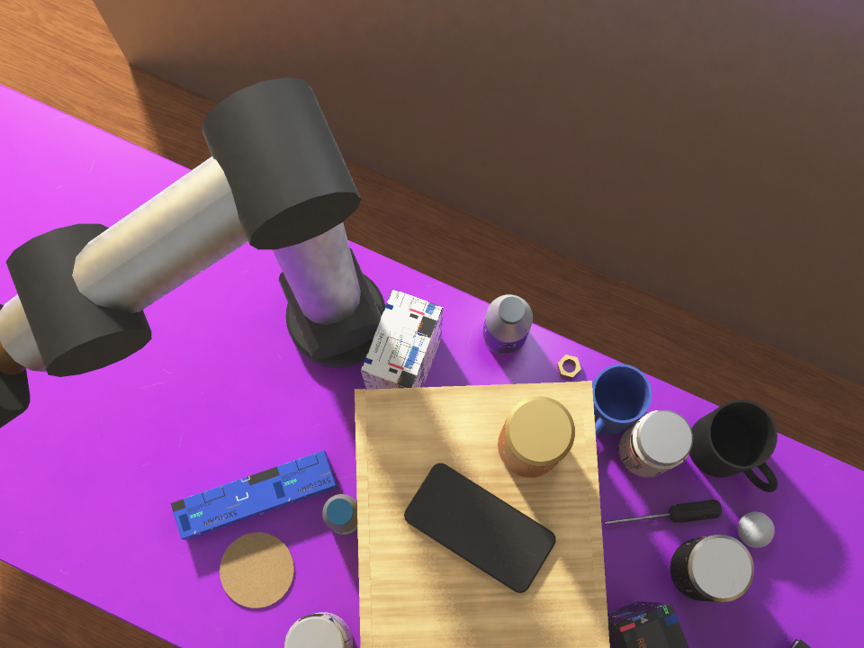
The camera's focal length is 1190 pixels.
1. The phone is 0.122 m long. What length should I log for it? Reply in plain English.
0.122 m, going by the figure you gave.
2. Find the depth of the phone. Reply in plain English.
The camera is 1.007 m from the phone.
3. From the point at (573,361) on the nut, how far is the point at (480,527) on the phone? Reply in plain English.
It comes to 0.289 m.
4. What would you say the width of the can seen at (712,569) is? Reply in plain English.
0.06 m wide.
